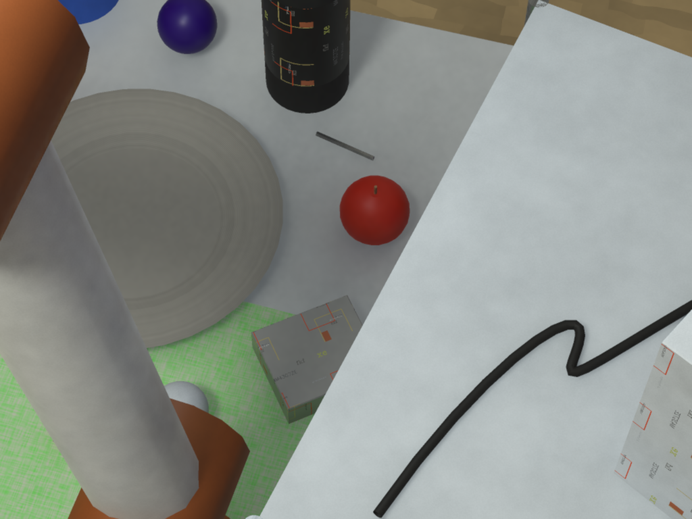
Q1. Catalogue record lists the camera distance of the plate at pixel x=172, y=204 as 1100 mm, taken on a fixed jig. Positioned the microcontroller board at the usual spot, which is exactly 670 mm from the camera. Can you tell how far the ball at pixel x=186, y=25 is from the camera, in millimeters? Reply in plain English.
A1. Depth: 1132 mm.

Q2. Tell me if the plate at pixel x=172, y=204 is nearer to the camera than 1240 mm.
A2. yes

